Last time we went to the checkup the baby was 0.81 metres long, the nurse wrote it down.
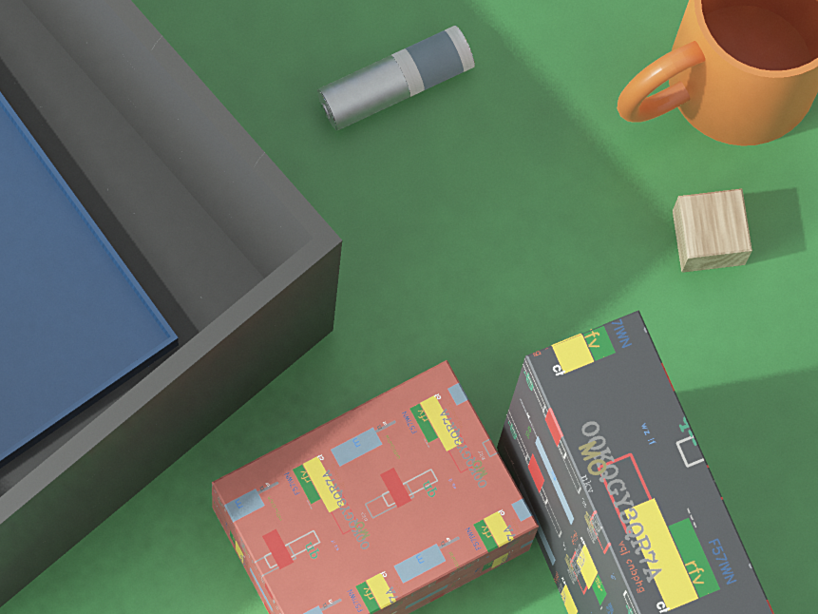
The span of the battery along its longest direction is 0.07 metres.
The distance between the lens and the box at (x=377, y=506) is 1.81 metres.
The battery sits 1.91 metres from the camera.
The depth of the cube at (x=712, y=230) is 1.88 metres.
